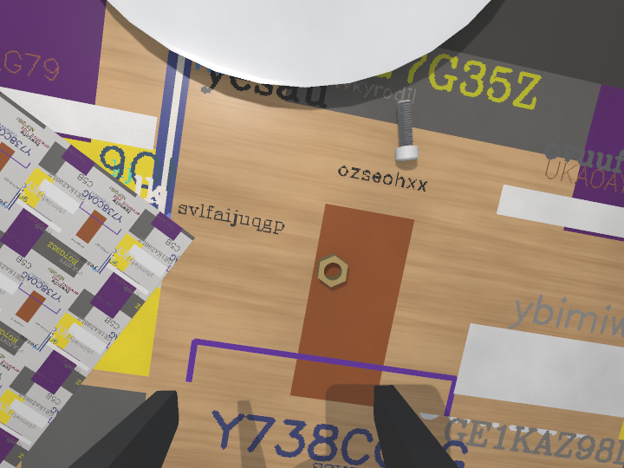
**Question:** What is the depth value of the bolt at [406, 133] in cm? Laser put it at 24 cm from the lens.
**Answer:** 24 cm

